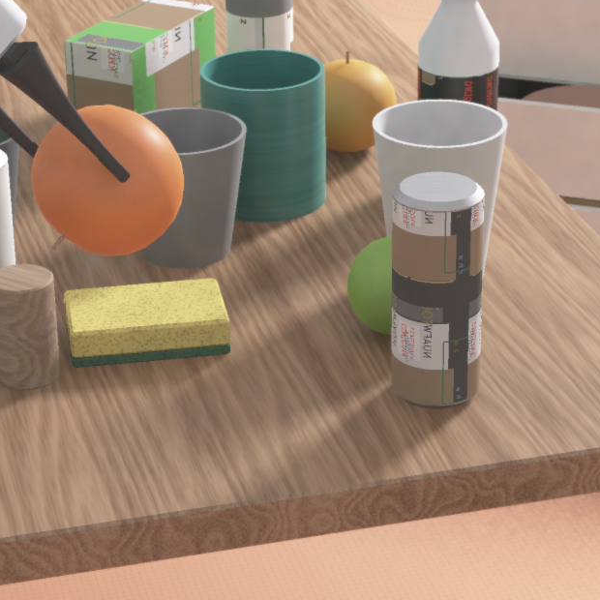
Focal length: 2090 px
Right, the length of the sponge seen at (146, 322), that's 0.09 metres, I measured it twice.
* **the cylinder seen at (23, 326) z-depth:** 1.14 metres.
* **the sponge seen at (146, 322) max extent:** 0.09 metres.
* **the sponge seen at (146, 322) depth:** 1.18 metres.
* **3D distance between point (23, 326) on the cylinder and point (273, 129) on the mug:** 0.26 metres.
